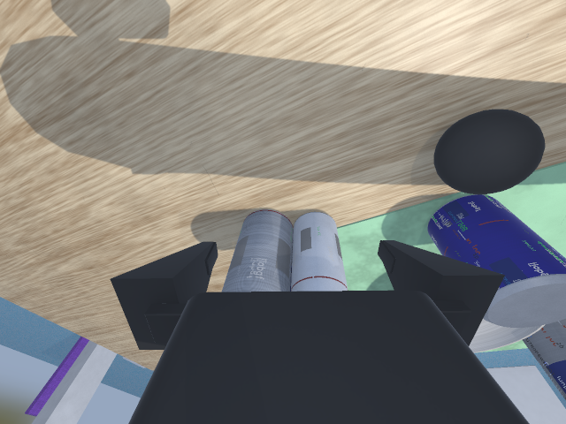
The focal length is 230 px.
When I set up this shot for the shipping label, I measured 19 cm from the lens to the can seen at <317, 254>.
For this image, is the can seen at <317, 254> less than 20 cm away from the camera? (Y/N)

Y.

